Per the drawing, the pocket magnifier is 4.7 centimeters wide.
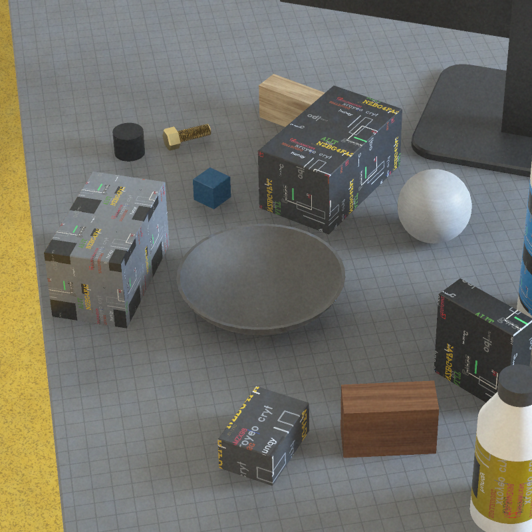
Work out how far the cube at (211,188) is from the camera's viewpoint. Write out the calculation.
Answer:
Actual span ~ 3.9 cm
Edge pixels: (193, 179), (230, 196)
Apparent span = sqrt((230 - 193)**2 + (196 - 179)**2) = 41 px
Focal length ~ 1640 px
Distance from the camera = focal length * actual span / apparent span = 1640 * 3.9 / 41 = 156.0 cm
